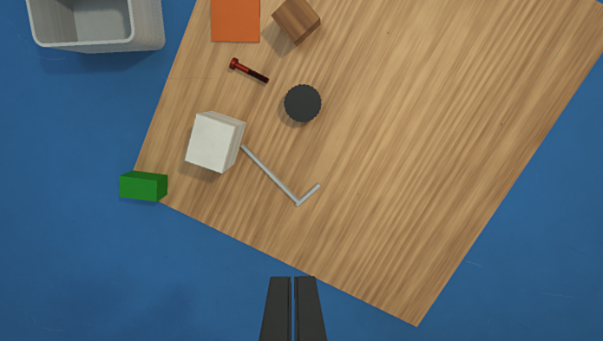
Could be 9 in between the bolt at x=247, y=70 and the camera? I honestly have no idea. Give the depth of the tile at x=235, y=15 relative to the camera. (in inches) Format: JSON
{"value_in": 12.5}

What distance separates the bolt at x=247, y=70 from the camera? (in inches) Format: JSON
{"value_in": 12.7}

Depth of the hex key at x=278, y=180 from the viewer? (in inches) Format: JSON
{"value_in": 13.7}

